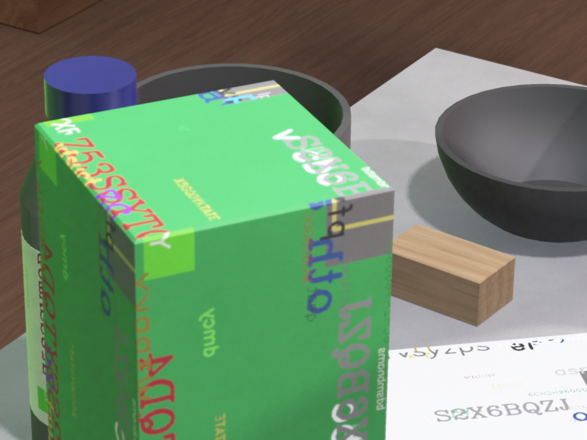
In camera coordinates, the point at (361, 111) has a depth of 1055 mm.
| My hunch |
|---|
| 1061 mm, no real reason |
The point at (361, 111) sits 1055 mm from the camera.
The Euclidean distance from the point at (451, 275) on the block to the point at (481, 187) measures 51 mm.
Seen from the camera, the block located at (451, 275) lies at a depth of 882 mm.
